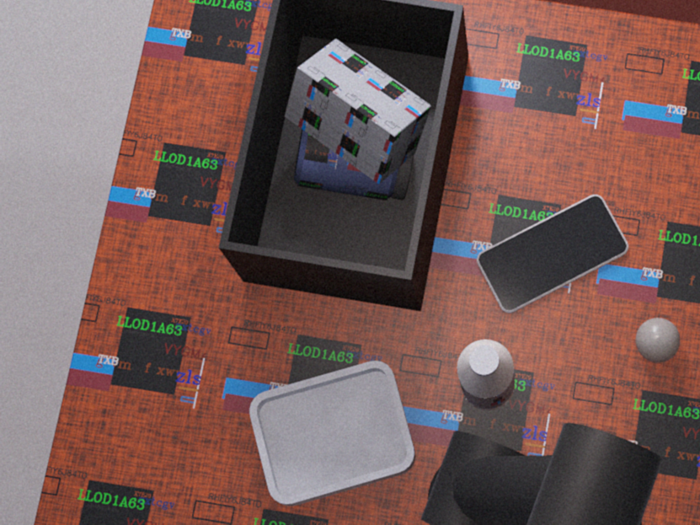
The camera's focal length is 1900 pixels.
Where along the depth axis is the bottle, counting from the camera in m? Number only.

1.92

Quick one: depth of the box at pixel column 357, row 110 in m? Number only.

1.97

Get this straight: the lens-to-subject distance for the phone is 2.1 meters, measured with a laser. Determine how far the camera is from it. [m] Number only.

2.1

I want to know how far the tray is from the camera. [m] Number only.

2.05

